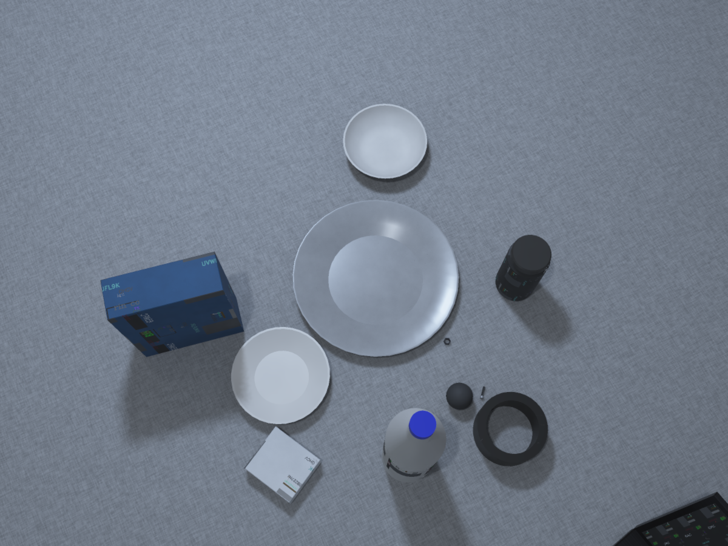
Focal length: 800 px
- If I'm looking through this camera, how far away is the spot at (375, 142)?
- 135 centimeters.
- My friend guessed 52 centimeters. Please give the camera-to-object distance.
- 135 centimeters.
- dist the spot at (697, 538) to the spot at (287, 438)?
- 56.7 centimeters.
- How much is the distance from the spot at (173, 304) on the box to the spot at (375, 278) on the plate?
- 34.8 centimeters.
